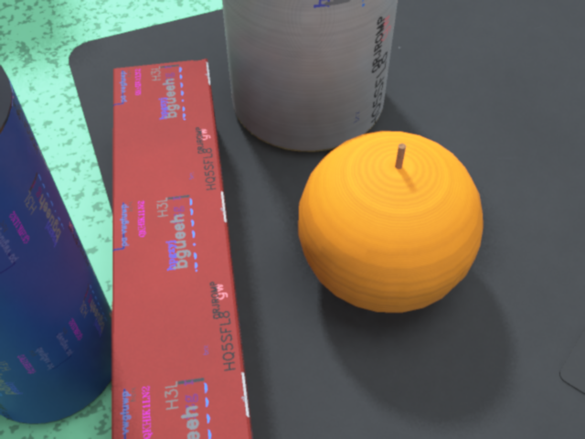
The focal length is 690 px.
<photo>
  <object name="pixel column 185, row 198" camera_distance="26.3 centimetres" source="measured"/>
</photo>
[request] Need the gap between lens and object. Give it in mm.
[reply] 263 millimeters
